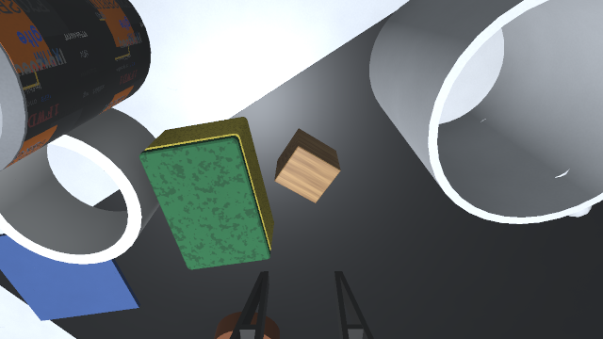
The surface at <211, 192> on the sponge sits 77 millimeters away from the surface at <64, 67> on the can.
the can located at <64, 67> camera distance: 99 millimeters
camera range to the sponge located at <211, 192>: 158 millimeters
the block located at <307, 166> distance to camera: 160 millimeters
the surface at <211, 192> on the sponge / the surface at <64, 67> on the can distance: 77 millimeters
